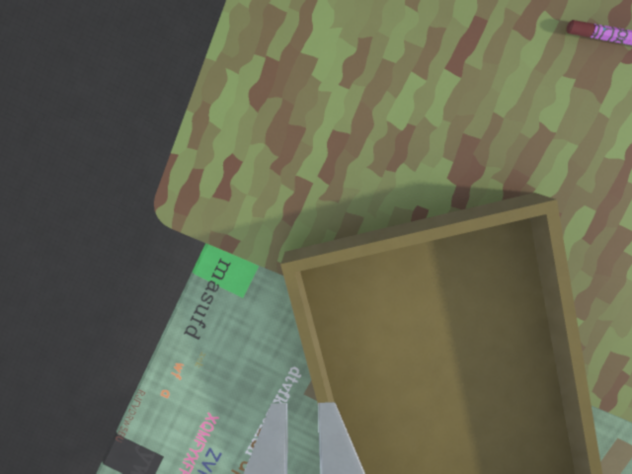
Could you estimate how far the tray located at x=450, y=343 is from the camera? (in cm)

Estimated at 33.9 cm.

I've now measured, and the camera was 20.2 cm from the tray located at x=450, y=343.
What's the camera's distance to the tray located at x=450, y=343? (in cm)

It's 20.2 cm away.

